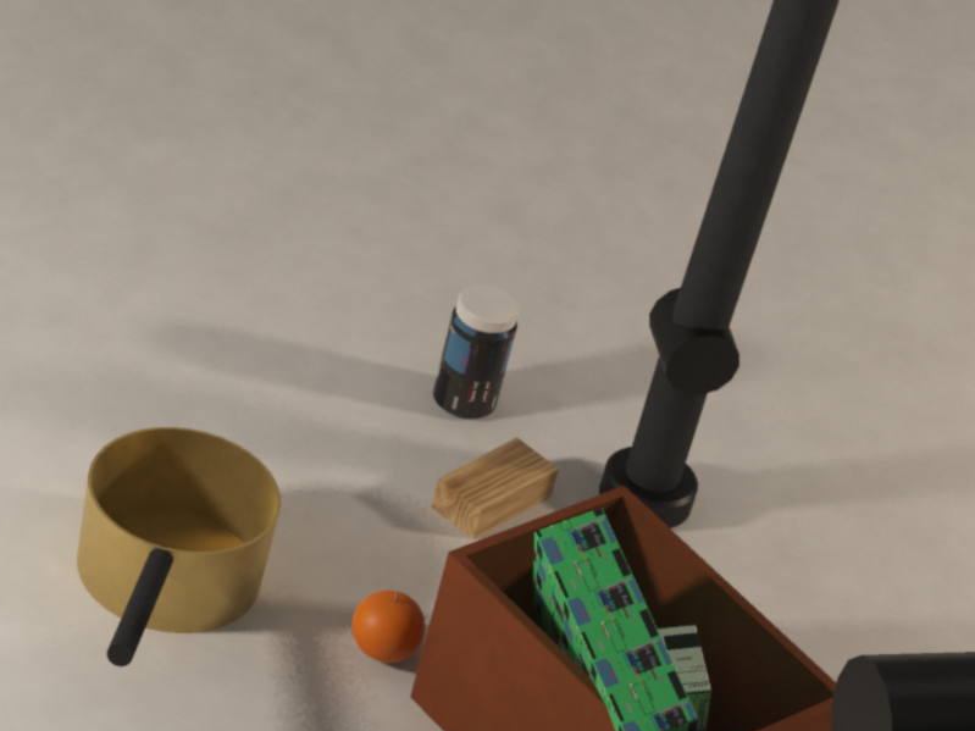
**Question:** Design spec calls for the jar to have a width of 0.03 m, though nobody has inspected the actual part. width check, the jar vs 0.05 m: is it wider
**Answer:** yep

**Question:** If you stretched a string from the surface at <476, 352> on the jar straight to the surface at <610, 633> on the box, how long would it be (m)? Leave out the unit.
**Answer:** 0.54

